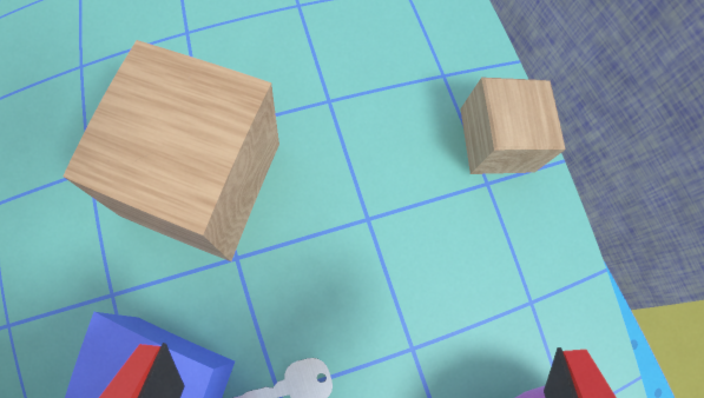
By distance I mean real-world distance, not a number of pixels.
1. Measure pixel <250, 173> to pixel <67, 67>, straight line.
5.1 inches
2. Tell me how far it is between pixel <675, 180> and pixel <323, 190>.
21.3 inches
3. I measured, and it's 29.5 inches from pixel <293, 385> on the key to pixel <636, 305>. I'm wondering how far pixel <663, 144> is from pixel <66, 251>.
24.9 inches
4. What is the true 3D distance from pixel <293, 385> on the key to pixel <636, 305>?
29.5 inches
